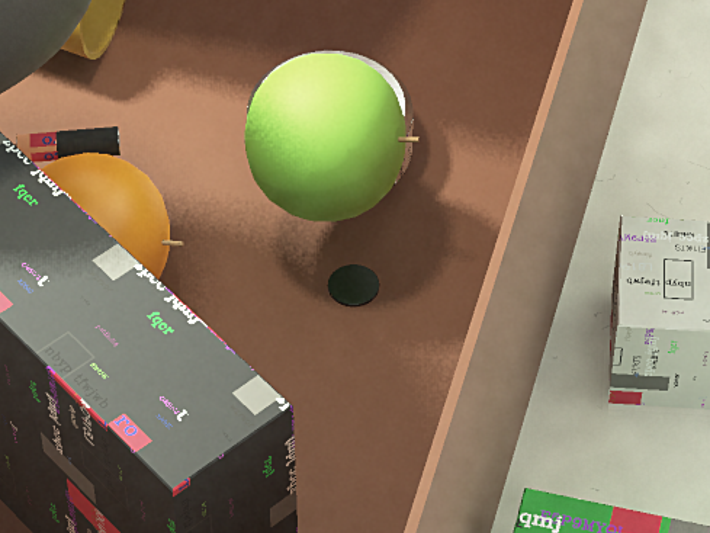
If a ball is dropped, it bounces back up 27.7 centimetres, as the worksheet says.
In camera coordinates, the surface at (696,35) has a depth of 148.3 centimetres.
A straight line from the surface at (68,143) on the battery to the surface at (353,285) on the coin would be 15.8 centimetres long.
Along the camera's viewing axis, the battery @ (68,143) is 134.6 centimetres out.
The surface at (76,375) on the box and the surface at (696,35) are 49.2 centimetres apart.
